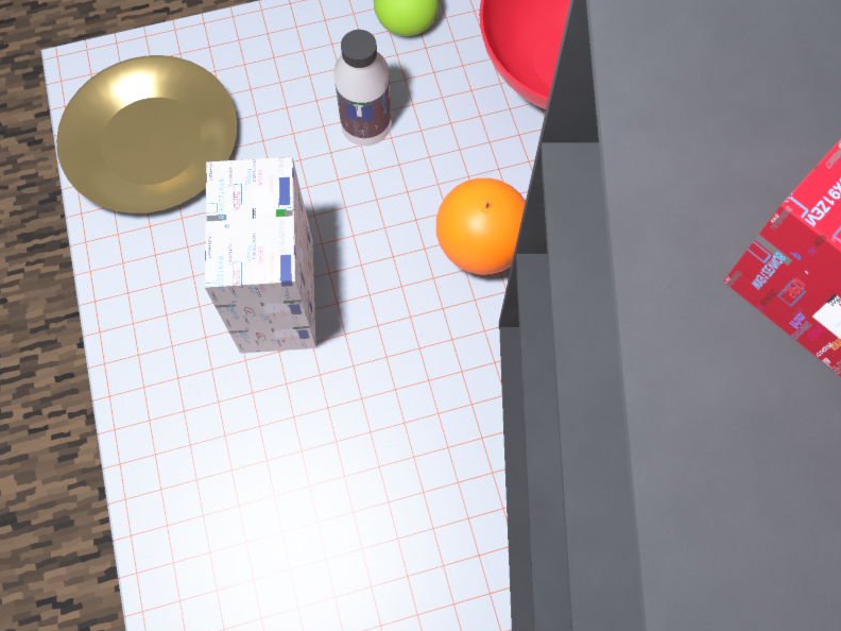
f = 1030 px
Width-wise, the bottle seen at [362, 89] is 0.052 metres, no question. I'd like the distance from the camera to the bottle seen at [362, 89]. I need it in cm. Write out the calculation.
Physical span ≈ 5.2 cm (as stated)
Opposite edges: (336, 89), (389, 85)
Apparent span = √((389 - 336)² + (89 - 85)²) = 53 px
Depth = focal length × physical span / apparent span = 1030 × 5.2 / 53 = 101.1 cm
